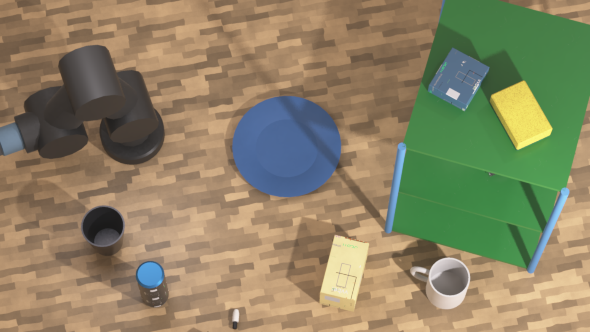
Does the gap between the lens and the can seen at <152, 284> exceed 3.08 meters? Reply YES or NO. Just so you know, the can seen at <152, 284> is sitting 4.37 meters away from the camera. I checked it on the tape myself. YES
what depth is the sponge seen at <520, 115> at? Around 4.02 meters
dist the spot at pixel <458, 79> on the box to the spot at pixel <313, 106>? Around 0.74 meters
